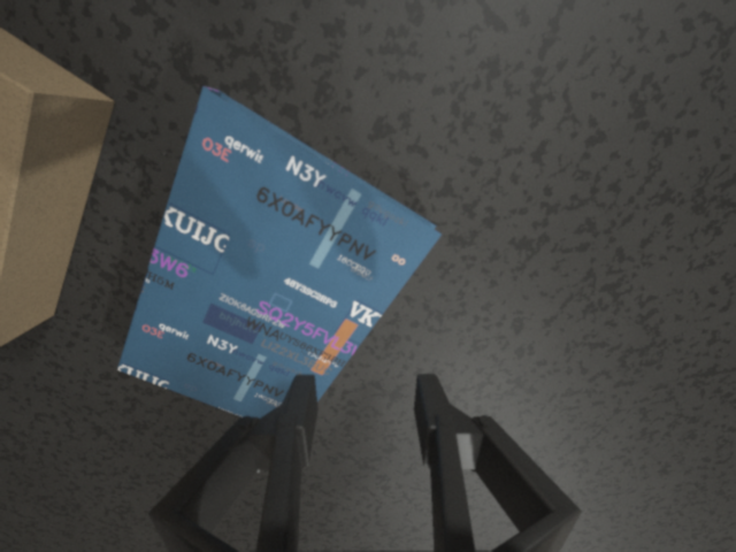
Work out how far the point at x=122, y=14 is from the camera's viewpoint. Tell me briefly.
It's roughly 119 mm from the lens.
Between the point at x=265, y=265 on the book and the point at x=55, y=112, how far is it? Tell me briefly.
About 94 mm, straight-line.
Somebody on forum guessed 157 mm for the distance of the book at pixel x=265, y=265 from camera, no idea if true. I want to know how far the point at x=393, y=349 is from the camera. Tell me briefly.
Maybe 193 mm.
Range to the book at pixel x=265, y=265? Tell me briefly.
The depth is 152 mm.
